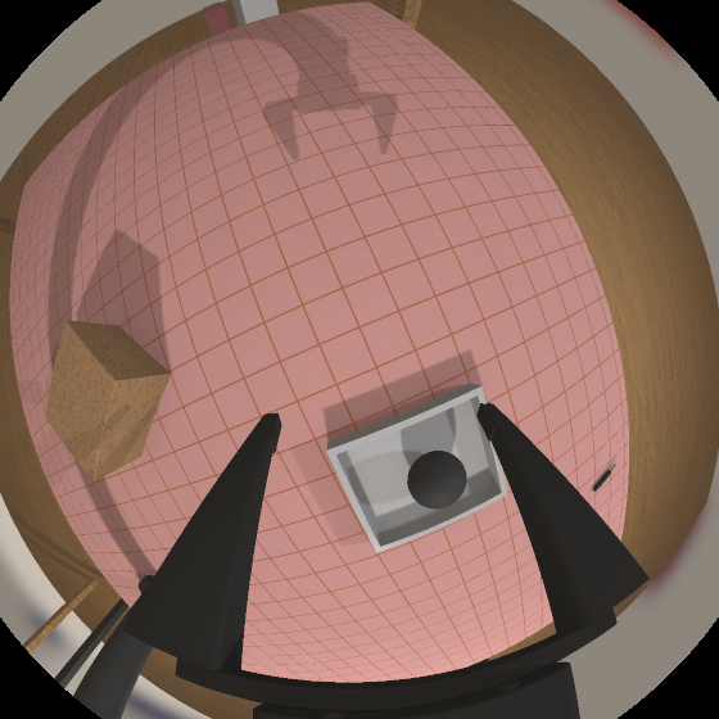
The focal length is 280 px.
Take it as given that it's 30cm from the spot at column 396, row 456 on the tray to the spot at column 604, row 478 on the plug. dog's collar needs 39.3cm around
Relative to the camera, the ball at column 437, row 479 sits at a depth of 18cm.
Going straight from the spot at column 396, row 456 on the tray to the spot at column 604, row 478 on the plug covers 30cm.
